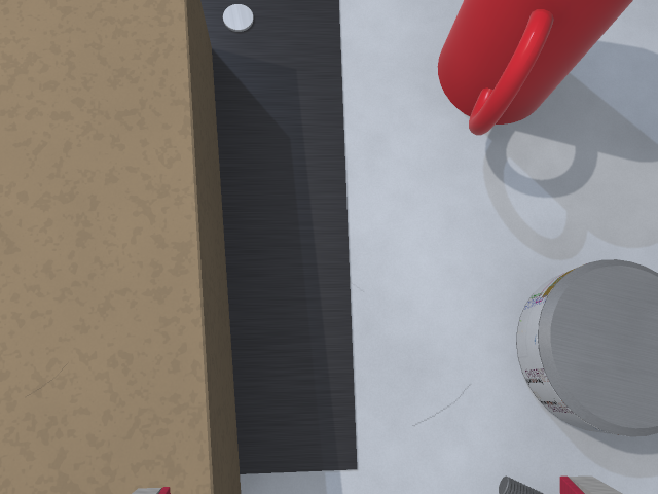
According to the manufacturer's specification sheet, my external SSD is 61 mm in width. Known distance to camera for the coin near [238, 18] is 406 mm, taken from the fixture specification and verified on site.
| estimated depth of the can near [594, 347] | 323 mm |
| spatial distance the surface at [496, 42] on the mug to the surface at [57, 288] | 273 mm |
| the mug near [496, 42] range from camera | 327 mm |
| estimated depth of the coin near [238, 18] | 406 mm |
